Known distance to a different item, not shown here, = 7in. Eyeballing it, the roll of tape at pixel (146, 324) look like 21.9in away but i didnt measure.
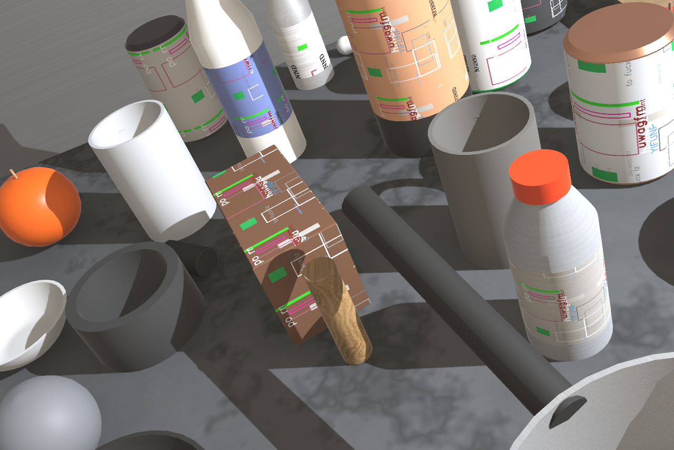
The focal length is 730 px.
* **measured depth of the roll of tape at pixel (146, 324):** 20.9in
